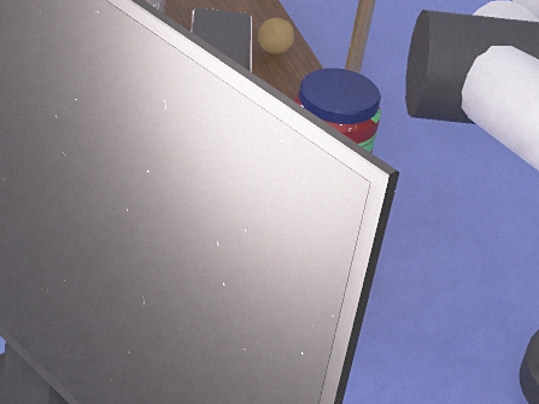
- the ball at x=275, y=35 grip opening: 0.04 m
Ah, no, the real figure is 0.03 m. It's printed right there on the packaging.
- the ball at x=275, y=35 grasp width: 0.03 m
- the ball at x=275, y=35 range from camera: 1.14 m
